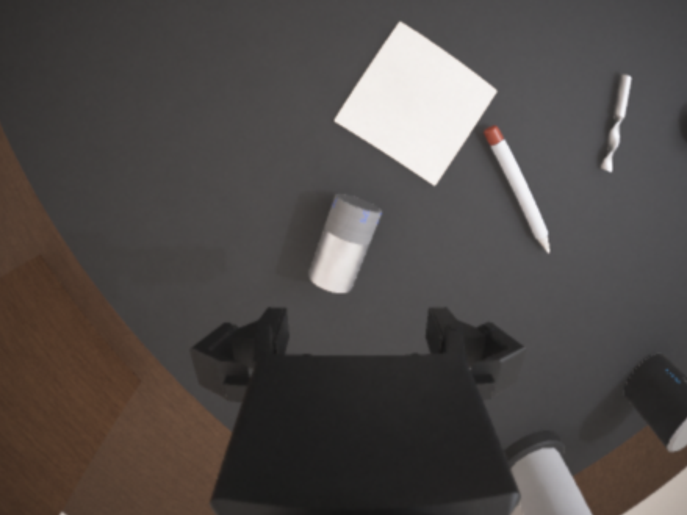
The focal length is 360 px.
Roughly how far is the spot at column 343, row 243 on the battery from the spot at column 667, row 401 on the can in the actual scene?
39 centimeters.

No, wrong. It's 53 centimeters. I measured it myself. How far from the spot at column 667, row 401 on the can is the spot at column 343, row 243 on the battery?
53 centimeters.

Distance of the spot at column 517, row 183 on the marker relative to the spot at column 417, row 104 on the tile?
13 centimeters.

